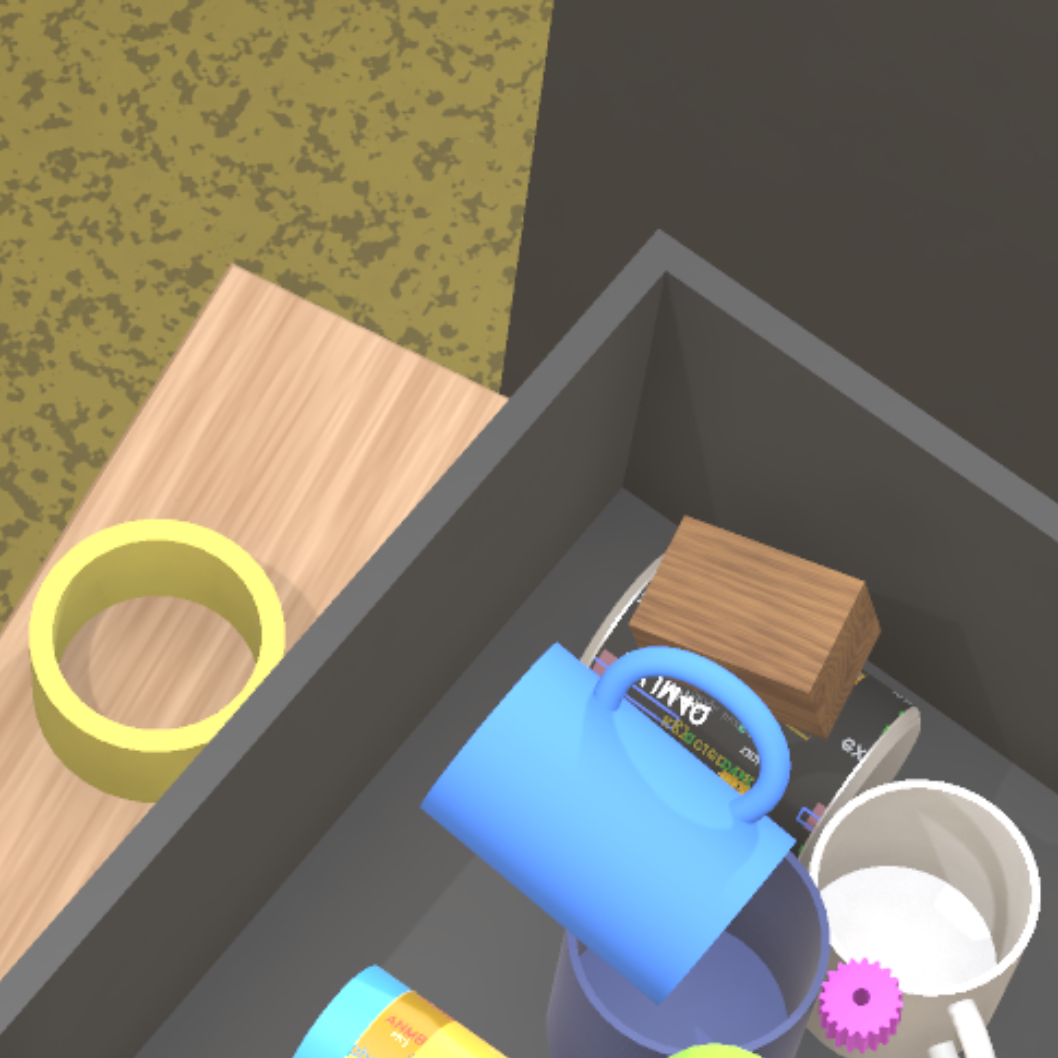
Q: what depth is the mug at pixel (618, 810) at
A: 1.5 m
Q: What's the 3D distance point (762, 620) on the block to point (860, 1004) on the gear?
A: 0.14 m
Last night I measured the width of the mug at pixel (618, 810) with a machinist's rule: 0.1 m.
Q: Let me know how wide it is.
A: 0.1 m
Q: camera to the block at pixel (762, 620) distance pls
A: 1.52 m
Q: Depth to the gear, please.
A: 1.51 m
